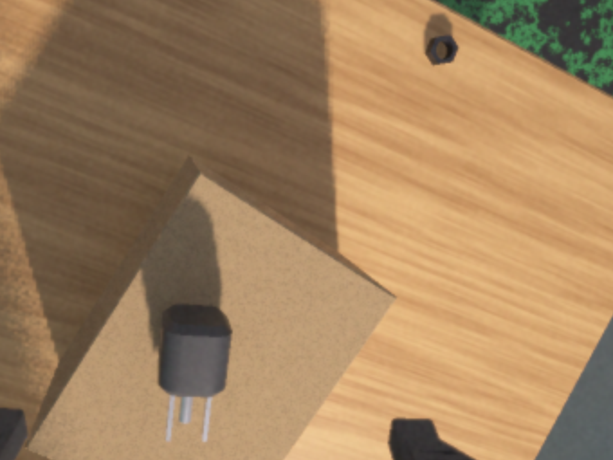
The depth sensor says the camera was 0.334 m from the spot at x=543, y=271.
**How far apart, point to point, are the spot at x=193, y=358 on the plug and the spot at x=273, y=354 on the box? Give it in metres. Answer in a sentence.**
I get 0.043 m.

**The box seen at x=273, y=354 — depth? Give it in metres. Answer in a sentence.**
The depth is 0.22 m.

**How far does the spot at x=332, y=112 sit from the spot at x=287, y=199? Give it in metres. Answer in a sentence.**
It comes to 0.048 m.

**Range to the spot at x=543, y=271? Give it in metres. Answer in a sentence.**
The camera is 0.334 m from the spot at x=543, y=271.

